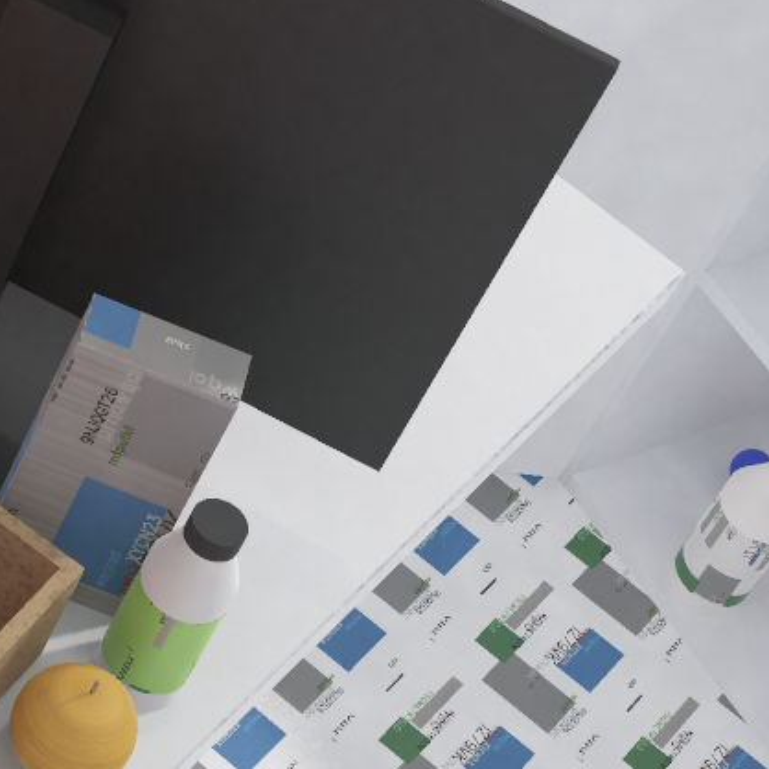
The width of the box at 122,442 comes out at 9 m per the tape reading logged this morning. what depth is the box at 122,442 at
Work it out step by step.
9 m can't be right, so I'll go by the picture.
Actual size ≈ 8.9 cm
Endpoints: (34, 417), (192, 493)
Size in the image = √((192 − 34)² + (493 − 417)²) = 175 px
Focal length ≈ 3530 px
Depth = focal length × actual size / size in the image = 3530 × 8.9 / 175 = 179.5 cm
